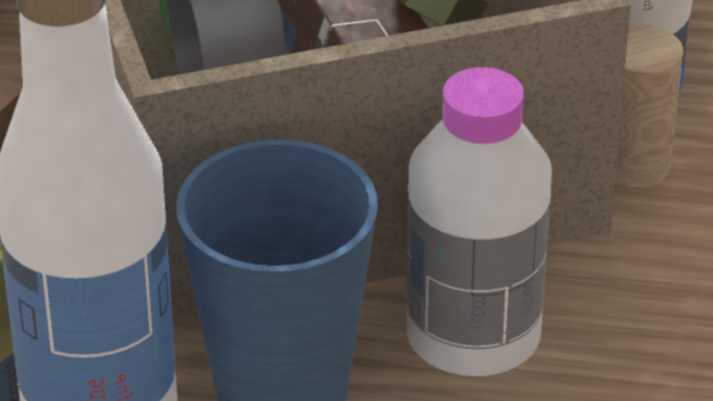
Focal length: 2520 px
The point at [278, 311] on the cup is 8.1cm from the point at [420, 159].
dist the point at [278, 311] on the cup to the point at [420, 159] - 8.1cm
